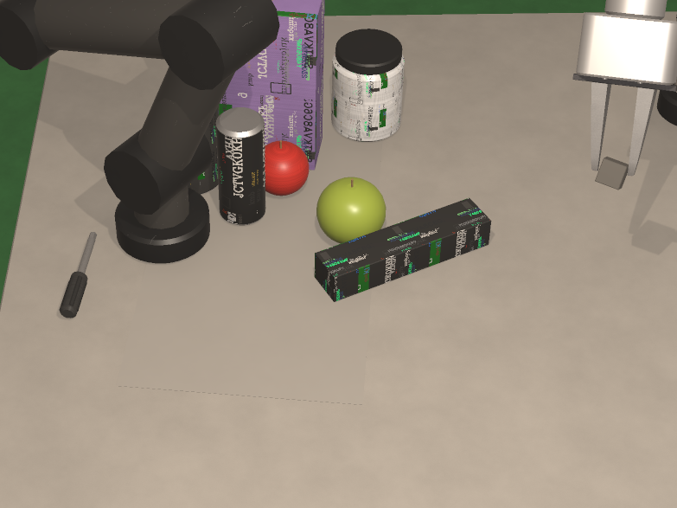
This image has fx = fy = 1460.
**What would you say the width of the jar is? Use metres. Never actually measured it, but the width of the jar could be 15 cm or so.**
0.08

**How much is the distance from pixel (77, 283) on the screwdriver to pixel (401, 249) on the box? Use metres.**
0.35

